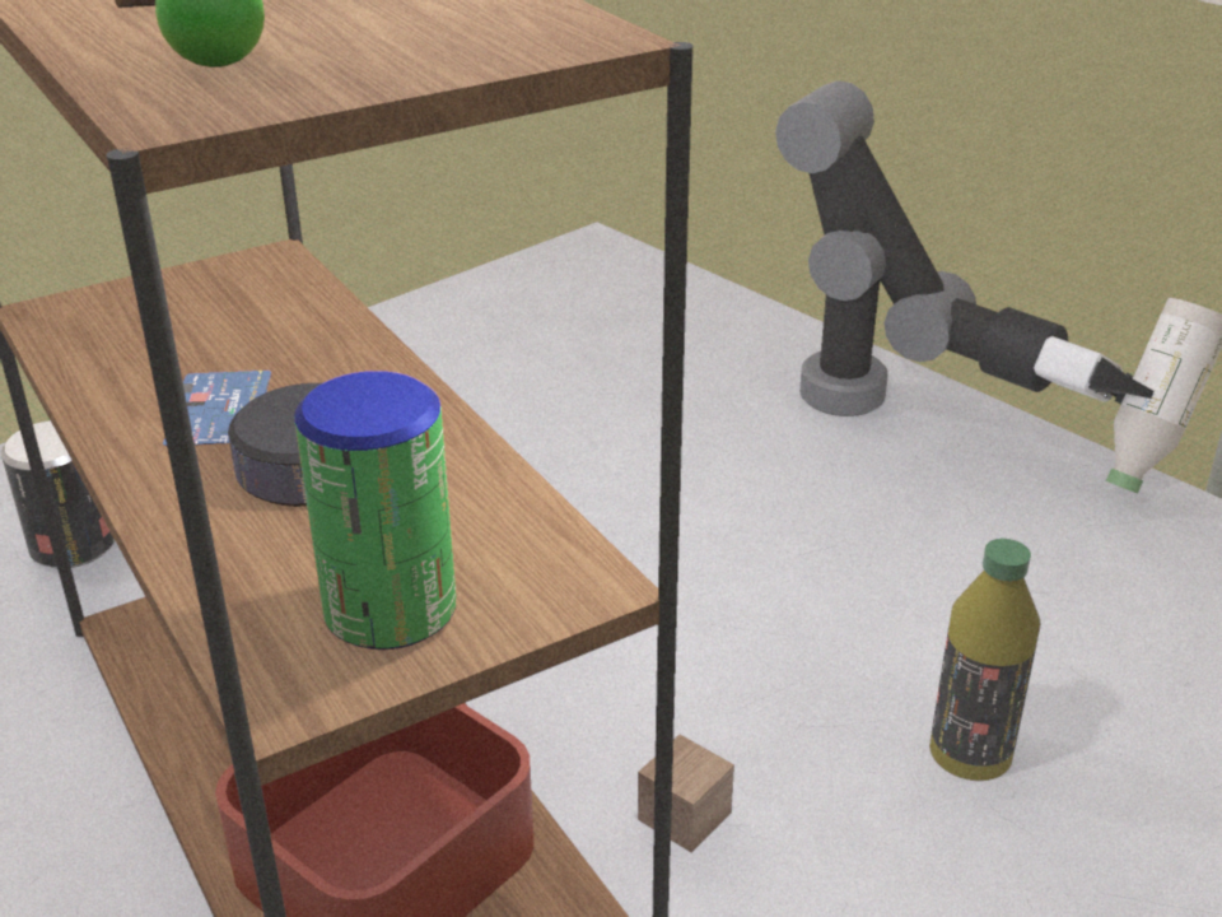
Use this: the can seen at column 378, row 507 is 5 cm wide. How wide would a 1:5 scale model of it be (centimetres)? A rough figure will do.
1 cm
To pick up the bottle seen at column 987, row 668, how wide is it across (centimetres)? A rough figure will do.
5 cm
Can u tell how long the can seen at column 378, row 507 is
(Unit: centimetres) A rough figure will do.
10 cm
